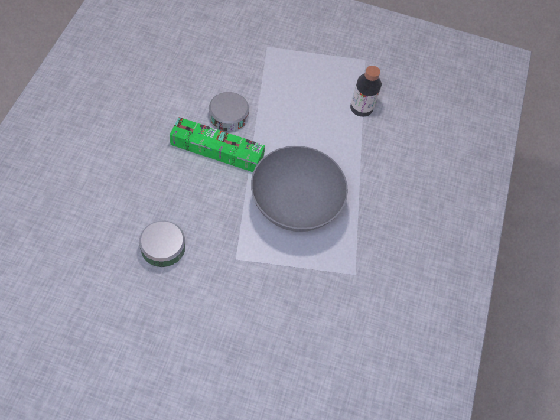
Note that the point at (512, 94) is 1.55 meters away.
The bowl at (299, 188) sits 1.37 meters from the camera.
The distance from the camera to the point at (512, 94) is 1.55 meters.
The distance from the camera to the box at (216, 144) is 1.36 meters.
